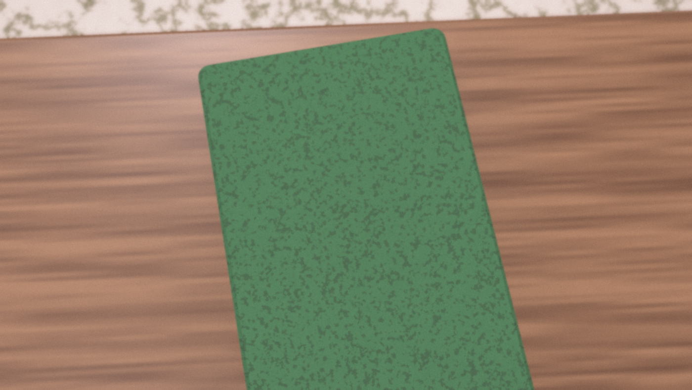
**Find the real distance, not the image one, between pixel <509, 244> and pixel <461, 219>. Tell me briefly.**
Between pixel <509, 244> and pixel <461, 219>, the distance is 29 mm.

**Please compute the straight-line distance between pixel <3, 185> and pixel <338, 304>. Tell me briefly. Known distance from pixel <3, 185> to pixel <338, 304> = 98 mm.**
From pixel <3, 185> to pixel <338, 304> it is 98 mm.

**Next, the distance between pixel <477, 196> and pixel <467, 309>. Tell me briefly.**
Between pixel <477, 196> and pixel <467, 309>, the distance is 27 mm.

